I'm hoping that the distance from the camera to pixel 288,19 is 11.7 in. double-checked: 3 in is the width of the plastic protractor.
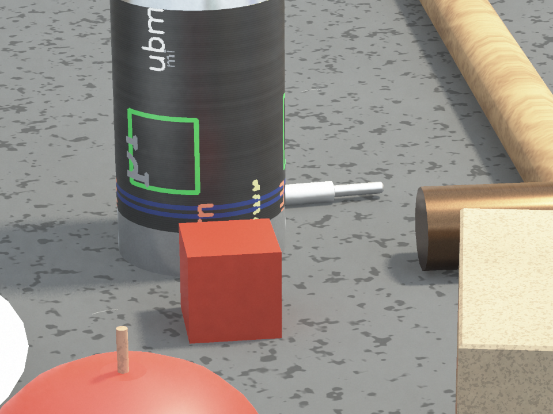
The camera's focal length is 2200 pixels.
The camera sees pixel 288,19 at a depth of 38.2 in.
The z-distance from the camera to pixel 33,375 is 24.7 in.
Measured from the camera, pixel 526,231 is 21.3 in away.
